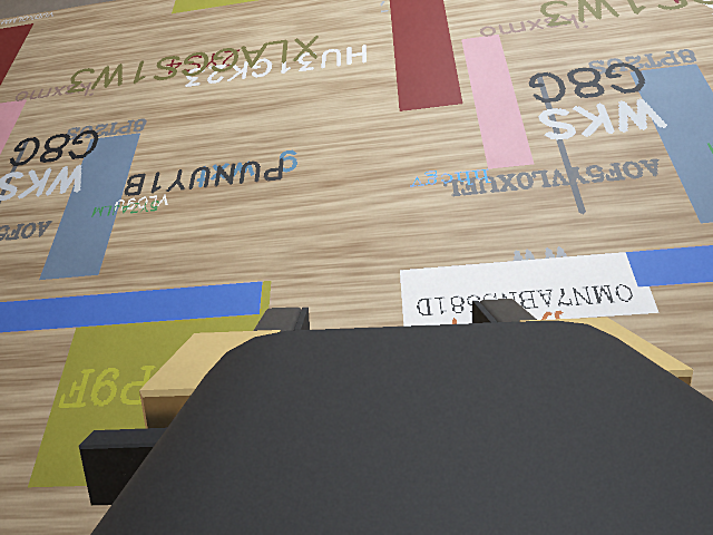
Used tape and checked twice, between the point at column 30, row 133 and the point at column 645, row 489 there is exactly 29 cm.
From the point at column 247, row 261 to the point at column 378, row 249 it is 5 cm.
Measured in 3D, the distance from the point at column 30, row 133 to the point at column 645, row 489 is 29 cm.
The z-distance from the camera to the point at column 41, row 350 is 17 cm.
